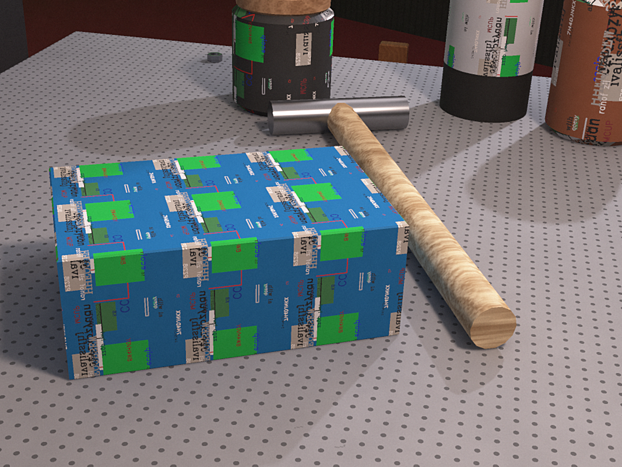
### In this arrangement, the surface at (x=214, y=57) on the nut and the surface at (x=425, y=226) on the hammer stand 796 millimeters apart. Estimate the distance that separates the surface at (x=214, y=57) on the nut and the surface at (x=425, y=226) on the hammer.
The straight-line distance between the surface at (x=214, y=57) on the nut and the surface at (x=425, y=226) on the hammer is 796 millimeters.

